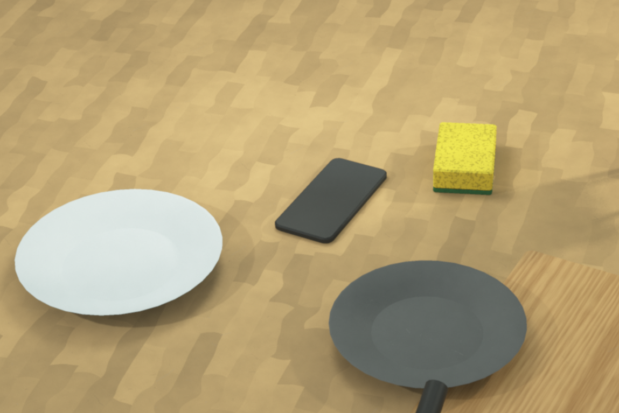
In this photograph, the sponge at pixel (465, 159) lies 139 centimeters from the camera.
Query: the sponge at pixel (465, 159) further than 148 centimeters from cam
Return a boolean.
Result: False
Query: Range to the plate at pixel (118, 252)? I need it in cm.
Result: 133 centimeters.
